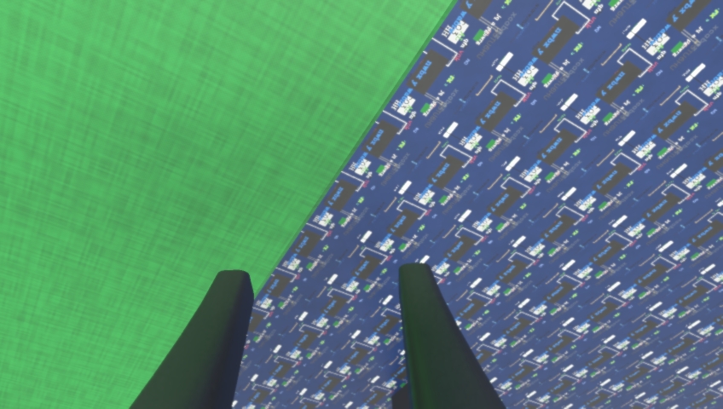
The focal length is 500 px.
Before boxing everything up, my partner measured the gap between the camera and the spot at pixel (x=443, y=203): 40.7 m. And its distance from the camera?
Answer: That 40.7 m doesn't fit this picture. I'd estimate 40.7 inches.
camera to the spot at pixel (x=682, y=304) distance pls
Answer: About 49.6 inches
